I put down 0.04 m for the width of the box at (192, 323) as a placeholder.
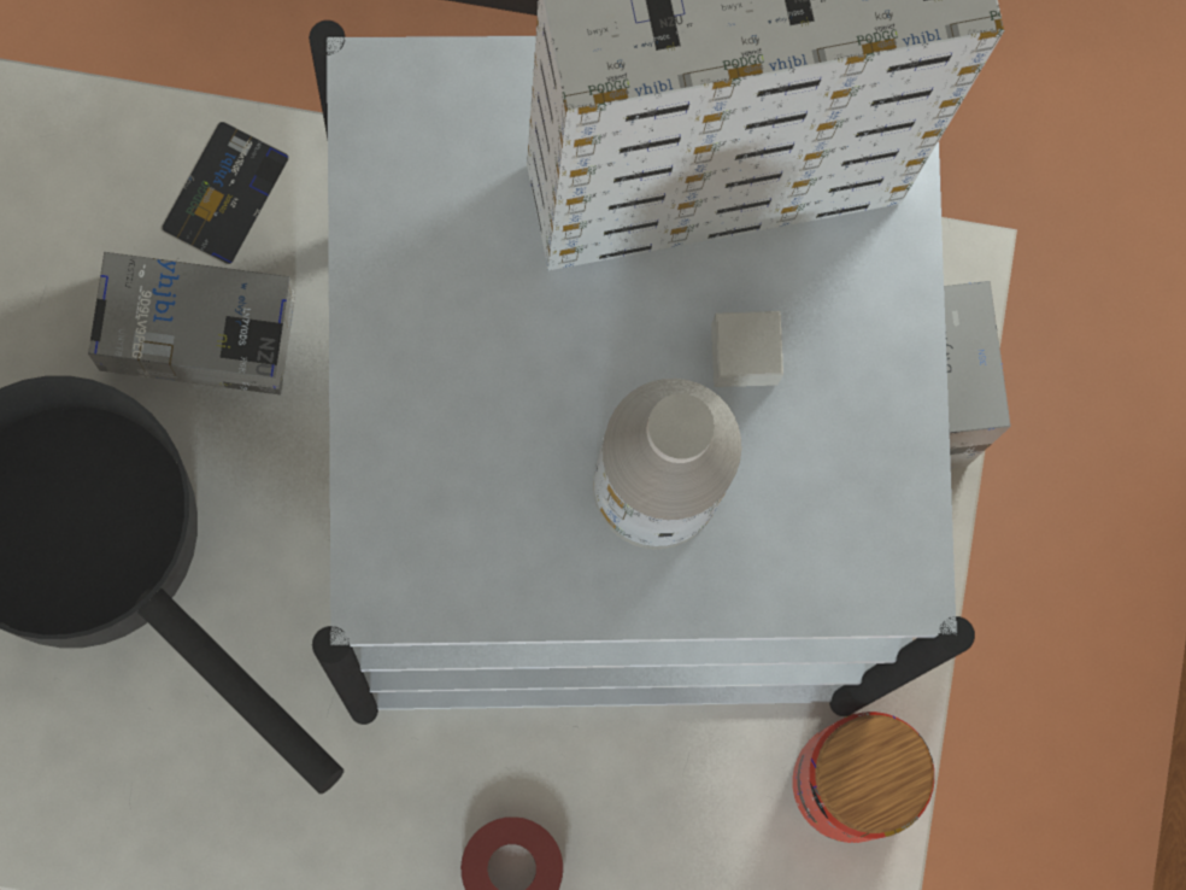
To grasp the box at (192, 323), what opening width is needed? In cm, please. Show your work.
Distance ≈ 210.2 cm
Edge pixels: (184, 382), (199, 265)
Size in pixels = √((199 − 184)² + (382 − 265)²) = 118 px
Focal length ≈ 3200 px
Actual size = distance × size in pixels / focal length = 210.2 × 118 / 3200 = 7.8 cm
